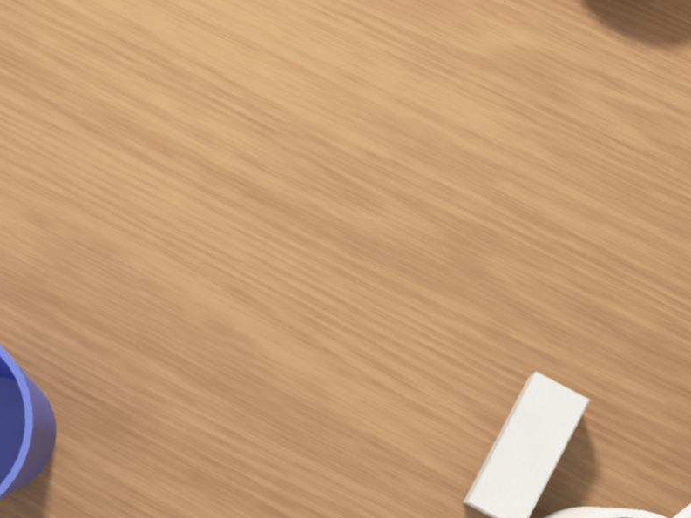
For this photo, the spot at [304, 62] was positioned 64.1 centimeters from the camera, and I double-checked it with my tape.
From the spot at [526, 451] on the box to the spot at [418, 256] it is 9.5 centimeters.
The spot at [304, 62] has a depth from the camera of 64.1 centimeters.
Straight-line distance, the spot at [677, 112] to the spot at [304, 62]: 15.3 centimeters.
